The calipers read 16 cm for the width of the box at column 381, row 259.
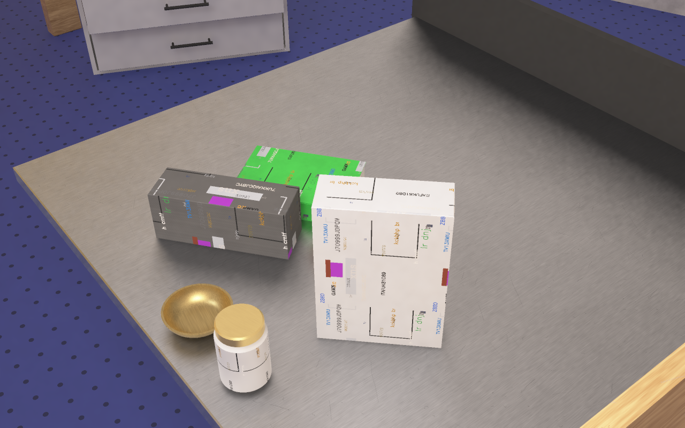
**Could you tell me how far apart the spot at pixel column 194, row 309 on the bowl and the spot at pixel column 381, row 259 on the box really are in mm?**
approximately 291 mm

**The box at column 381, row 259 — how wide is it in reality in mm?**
160 mm

